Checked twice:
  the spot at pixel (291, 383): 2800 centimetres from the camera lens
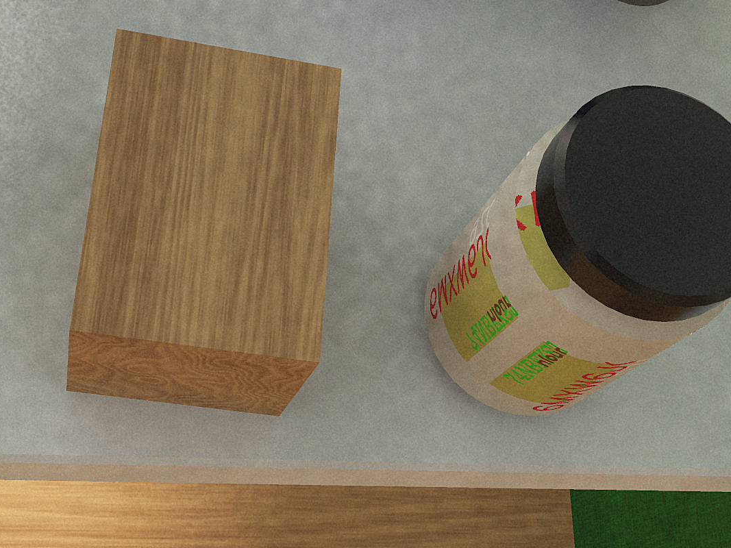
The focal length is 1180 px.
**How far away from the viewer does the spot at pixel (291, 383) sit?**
It looks closer to 31 centimetres, so I'd double-check that 2800 centimetres.

